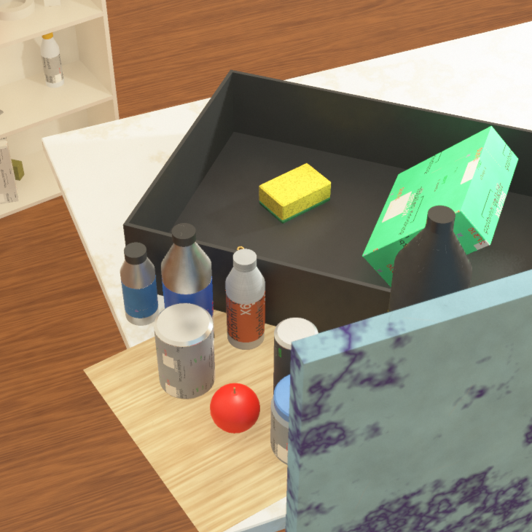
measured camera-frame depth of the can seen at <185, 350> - 1.3m.
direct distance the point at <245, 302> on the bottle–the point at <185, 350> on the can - 0.12m.
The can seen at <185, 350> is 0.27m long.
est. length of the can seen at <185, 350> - 0.27m.
